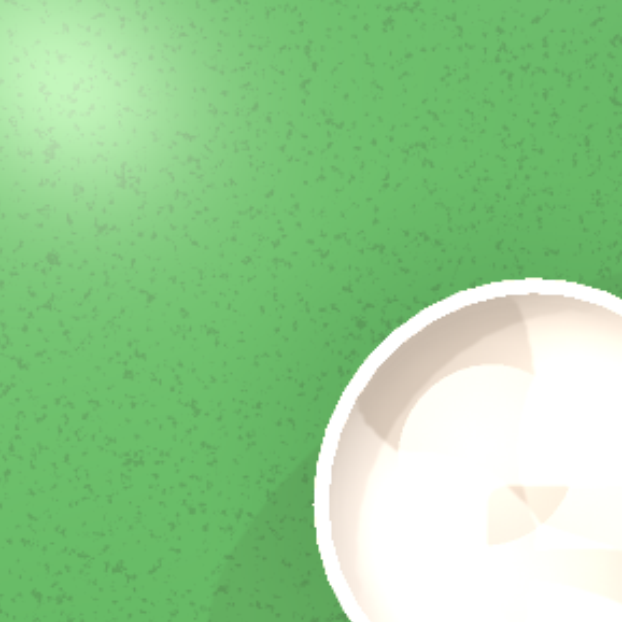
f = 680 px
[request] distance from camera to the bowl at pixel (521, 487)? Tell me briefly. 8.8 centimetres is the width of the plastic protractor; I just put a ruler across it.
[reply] The camera sees the bowl at pixel (521, 487) at a depth of 17.3 centimetres.
